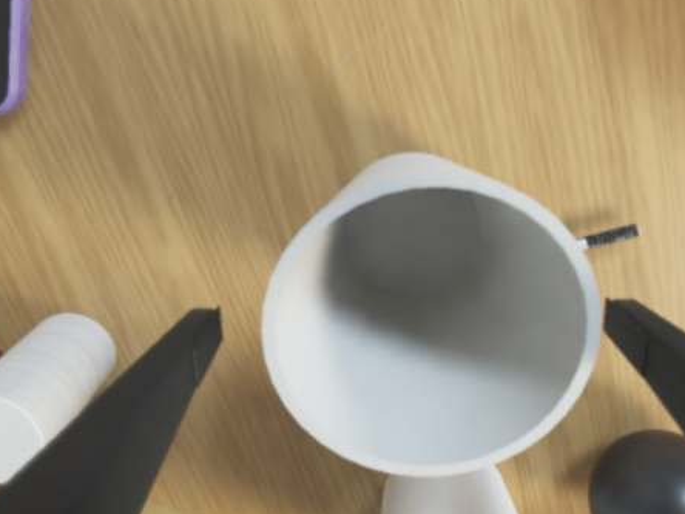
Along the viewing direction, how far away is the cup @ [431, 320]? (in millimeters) Around 193 mm.
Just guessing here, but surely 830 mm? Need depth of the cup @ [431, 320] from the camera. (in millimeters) Around 193 mm.
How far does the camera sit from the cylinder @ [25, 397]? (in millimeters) Around 179 mm.
